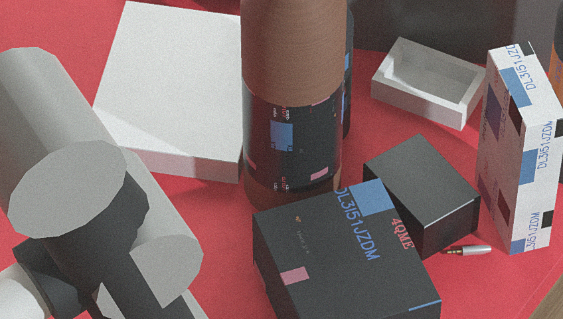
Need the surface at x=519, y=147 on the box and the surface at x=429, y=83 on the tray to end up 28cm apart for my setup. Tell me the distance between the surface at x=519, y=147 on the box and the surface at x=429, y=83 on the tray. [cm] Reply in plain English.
The 3D distance between the surface at x=519, y=147 on the box and the surface at x=429, y=83 on the tray comes to 24 cm.

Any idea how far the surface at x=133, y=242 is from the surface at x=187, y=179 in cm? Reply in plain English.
As the crow flies, the surface at x=133, y=242 to the surface at x=187, y=179 is 49 cm.

